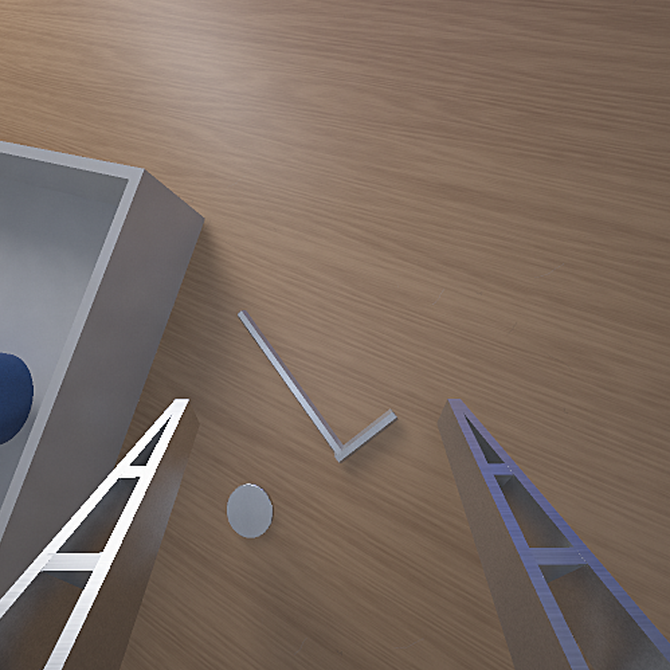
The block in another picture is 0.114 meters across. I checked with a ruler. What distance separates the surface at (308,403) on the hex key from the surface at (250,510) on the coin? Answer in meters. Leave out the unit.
0.057
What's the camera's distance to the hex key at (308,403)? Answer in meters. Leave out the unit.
0.135
